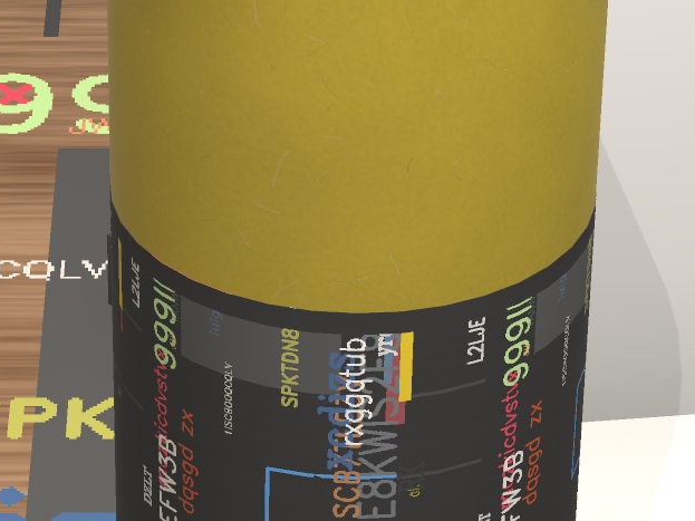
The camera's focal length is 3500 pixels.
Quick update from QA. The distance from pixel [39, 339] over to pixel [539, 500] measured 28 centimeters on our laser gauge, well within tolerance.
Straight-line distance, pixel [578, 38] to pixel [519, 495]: 9 centimeters.
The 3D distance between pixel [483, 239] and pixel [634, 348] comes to 24 centimeters.
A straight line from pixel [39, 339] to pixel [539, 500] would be 28 centimeters long.
